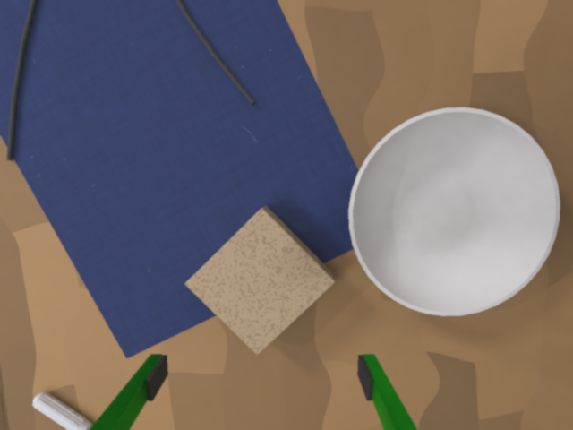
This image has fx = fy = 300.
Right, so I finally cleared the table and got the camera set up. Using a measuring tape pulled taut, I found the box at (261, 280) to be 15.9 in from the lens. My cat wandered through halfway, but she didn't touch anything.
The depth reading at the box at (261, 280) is 15.9 in.
